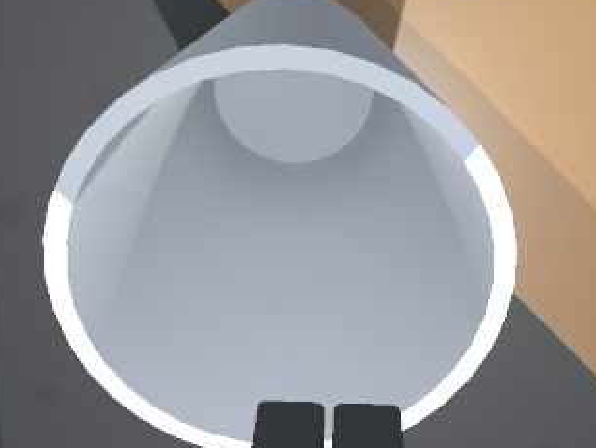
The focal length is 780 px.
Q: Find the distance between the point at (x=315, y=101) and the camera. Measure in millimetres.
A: 198
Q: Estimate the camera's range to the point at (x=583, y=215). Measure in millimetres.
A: 215
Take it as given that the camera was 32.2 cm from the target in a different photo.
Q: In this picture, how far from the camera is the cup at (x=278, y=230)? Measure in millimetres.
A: 176
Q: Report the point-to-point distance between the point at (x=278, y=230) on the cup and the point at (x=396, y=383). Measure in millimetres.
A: 59
